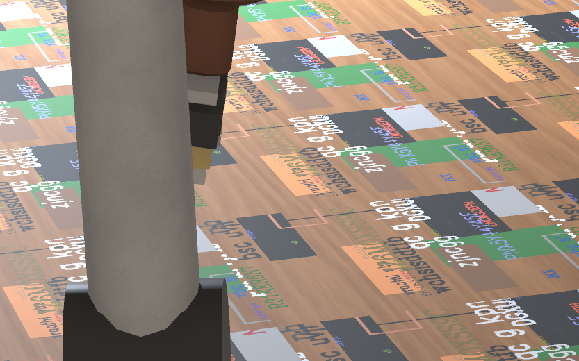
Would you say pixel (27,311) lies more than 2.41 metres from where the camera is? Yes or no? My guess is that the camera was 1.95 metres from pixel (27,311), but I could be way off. no
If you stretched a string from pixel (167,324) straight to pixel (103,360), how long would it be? ~0.03 metres
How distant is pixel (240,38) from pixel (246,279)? ~0.53 metres
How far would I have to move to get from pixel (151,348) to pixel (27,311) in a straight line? ~0.51 metres
